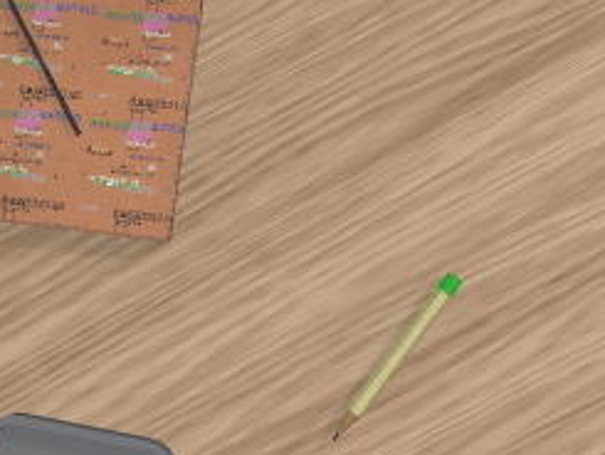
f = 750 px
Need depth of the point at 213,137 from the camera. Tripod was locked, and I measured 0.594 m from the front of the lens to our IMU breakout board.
0.4 m
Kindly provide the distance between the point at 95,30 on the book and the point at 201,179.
0.097 m
